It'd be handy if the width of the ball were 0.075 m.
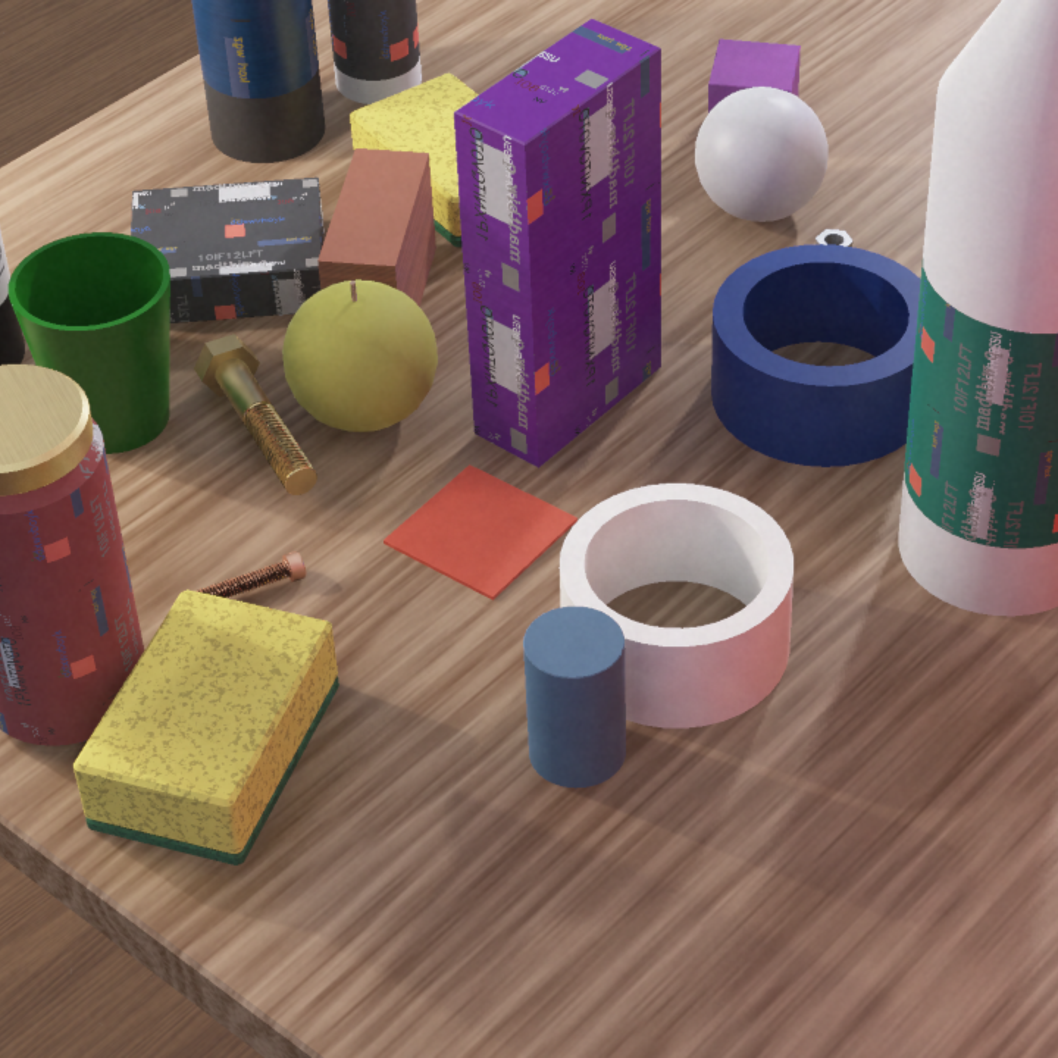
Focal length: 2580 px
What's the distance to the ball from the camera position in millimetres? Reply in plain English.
It's about 1260 mm away.
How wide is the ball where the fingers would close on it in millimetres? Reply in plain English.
65 mm
